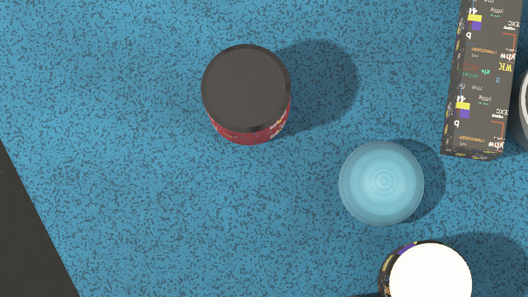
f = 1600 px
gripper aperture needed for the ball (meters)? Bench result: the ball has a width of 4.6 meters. Roughly 0.065 meters. The 4.6 meters figure must have the wrong number or unit.
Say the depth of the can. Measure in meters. approximately 1.161 meters
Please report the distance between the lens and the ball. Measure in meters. approximately 1.208 meters
